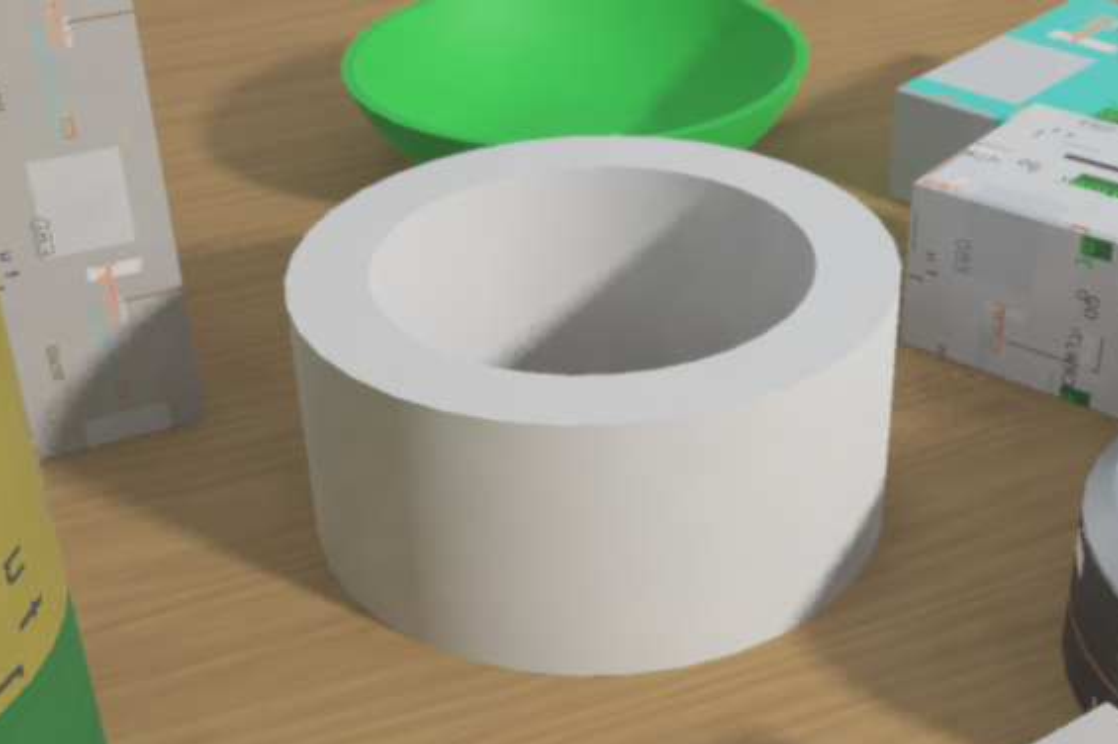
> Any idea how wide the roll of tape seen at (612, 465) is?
97 millimetres
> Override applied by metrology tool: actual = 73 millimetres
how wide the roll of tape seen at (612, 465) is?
73 millimetres
